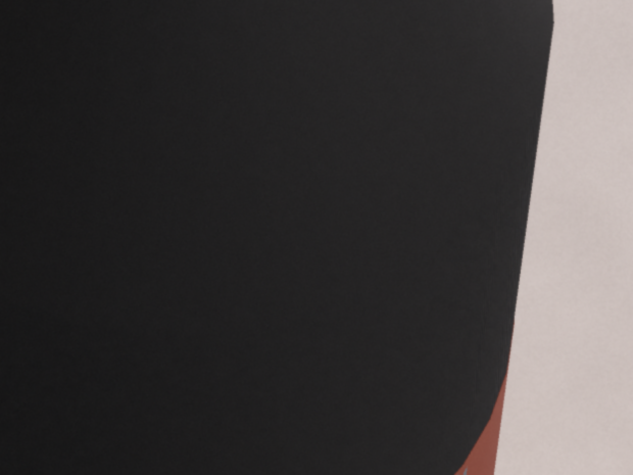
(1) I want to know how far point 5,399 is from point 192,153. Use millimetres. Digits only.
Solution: 56
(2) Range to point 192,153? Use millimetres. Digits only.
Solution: 367
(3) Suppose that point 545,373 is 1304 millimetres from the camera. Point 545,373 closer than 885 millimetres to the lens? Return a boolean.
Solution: False
